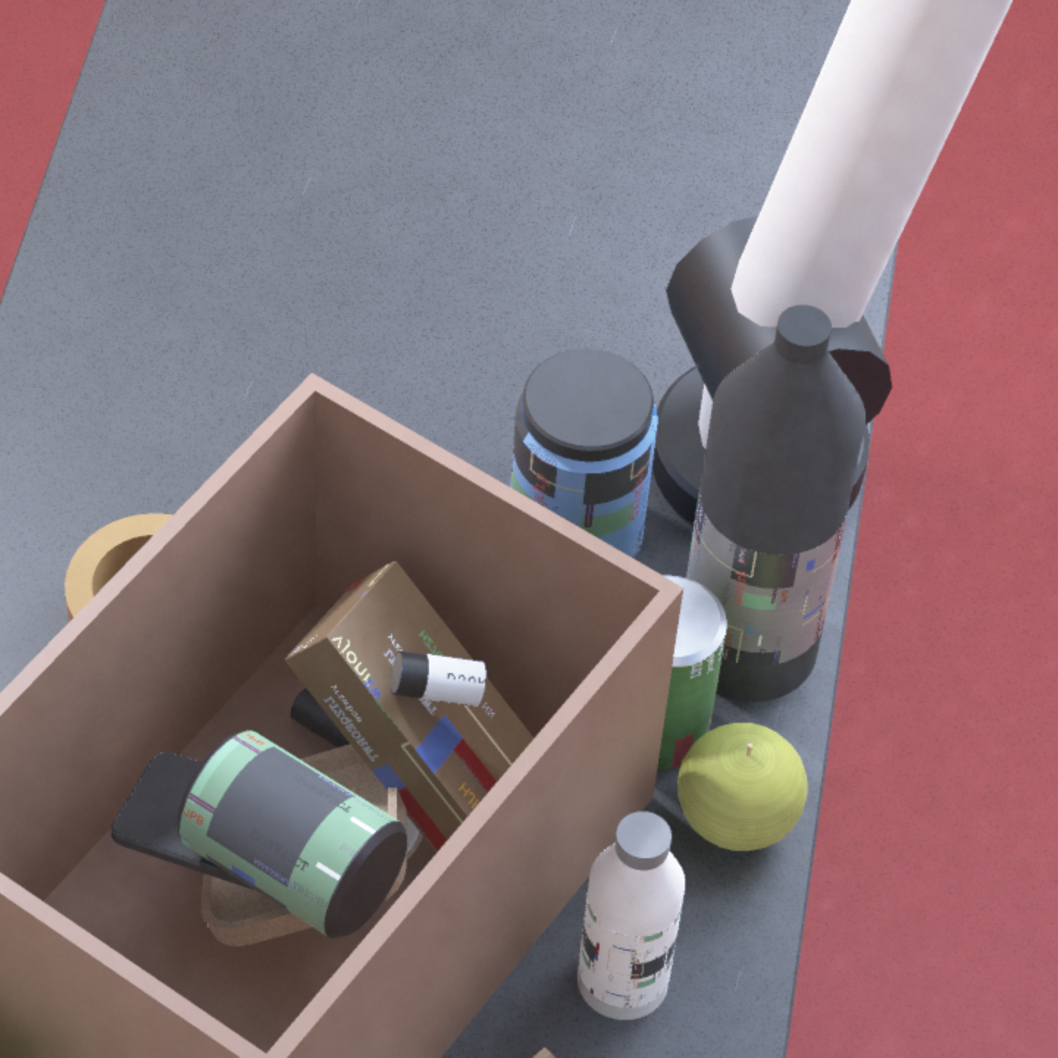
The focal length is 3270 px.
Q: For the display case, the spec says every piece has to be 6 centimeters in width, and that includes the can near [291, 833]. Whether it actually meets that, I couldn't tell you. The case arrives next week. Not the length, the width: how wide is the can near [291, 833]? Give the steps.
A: Distance from the camera ~ 178.9 cm
Opposite edges: (256, 890), (327, 776)
Size in pixels = sqrt((327 - 256)**2 + (890 - 776)**2) = 134 px
Physical size = distance from the camera * size in pixels / focal length = 178.9 * 134 / 3270 = 7.3 cm
